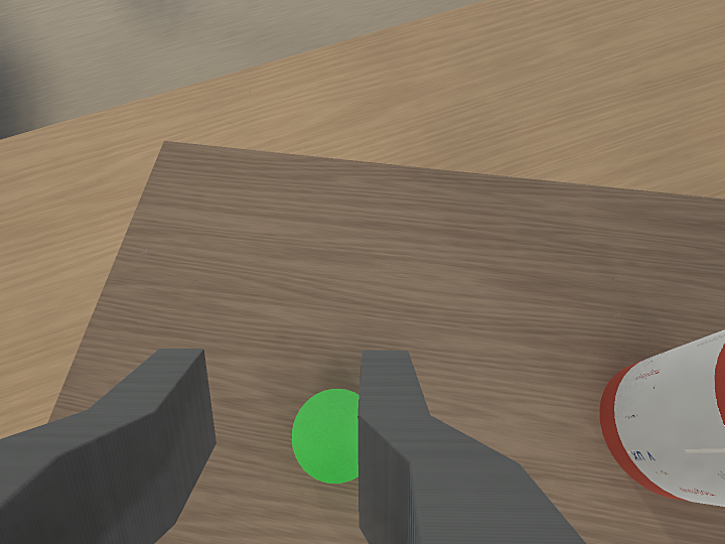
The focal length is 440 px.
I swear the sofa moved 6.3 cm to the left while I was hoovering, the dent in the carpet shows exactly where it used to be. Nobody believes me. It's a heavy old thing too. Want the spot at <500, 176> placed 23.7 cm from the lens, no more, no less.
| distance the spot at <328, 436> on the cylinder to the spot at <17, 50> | 57.2 cm. |
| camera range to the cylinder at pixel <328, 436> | 19.1 cm. |
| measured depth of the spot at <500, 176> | 26.5 cm. |
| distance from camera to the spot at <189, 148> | 28.4 cm. |
